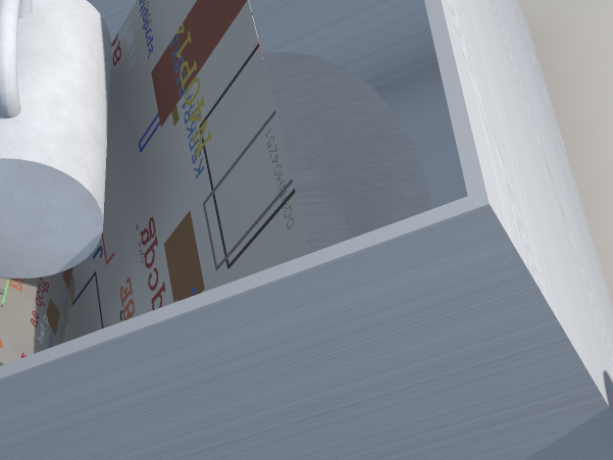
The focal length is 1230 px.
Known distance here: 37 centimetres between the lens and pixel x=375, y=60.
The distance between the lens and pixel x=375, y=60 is 37 centimetres.
